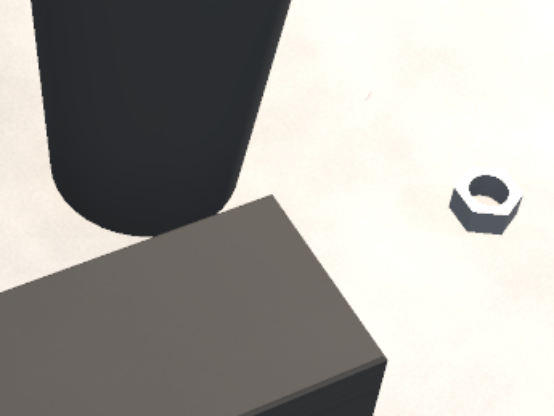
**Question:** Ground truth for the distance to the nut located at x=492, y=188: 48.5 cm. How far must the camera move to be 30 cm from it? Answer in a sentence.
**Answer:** It works out to 18.5 cm.

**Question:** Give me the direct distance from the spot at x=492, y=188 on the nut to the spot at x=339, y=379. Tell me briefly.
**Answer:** Straight line: 15.5 cm.

